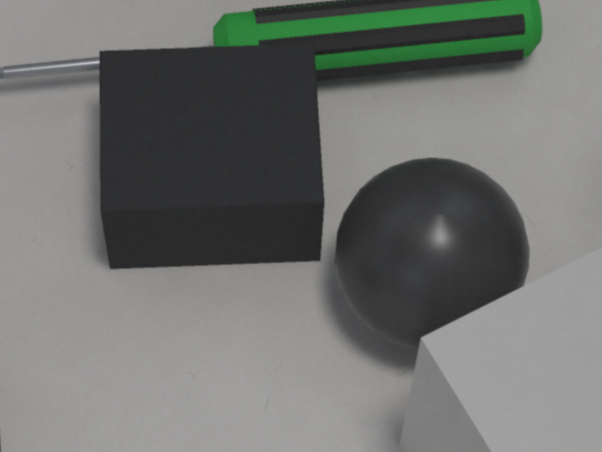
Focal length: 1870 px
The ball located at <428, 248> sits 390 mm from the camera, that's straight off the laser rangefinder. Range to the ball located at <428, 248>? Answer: 390 mm
